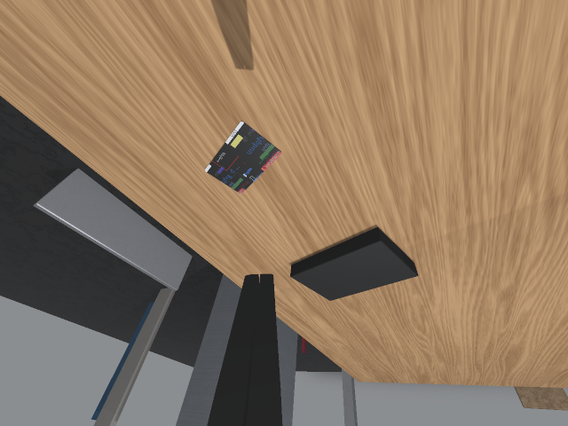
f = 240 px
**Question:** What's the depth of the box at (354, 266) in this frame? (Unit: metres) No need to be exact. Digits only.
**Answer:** 0.36

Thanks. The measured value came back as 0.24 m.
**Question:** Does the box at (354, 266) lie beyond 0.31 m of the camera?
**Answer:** No.

